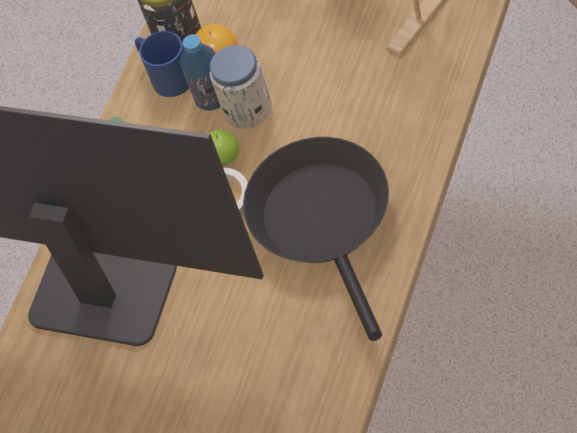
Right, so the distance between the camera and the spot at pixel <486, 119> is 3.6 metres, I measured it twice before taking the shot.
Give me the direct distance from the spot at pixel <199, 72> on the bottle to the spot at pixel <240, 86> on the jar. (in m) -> 0.09
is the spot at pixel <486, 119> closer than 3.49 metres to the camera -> no
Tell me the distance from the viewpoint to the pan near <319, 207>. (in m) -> 2.67
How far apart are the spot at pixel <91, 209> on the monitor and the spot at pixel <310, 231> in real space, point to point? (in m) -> 0.43
